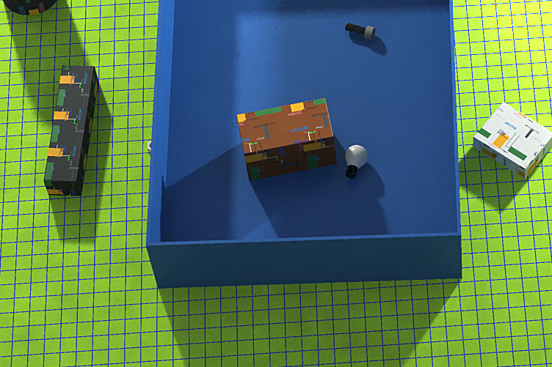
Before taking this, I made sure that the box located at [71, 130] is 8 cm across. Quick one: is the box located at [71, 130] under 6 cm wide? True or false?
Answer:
false
